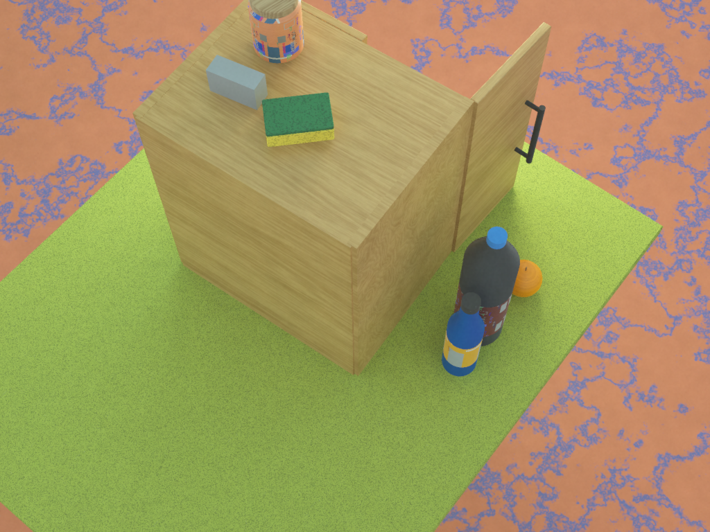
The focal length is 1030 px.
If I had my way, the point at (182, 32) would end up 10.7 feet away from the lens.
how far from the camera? Depth: 10.4 feet.
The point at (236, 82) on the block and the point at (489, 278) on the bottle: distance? Roughly 1.6 feet in a straight line.
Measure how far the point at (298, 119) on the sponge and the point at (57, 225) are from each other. About 5.2 feet, straight-line.
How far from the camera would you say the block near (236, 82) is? 4.7 feet or so.
